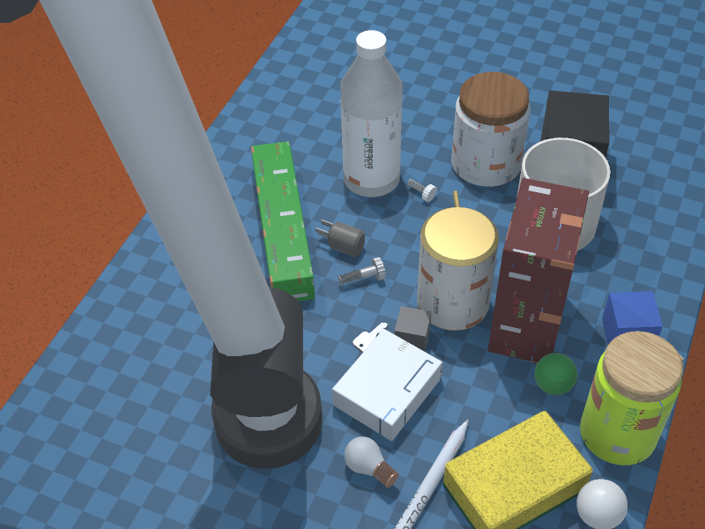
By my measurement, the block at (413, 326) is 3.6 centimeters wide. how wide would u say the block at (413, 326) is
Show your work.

True size = 3.6 cm (from the question)
There's nothing to calculate: the width is 3.6 cm.
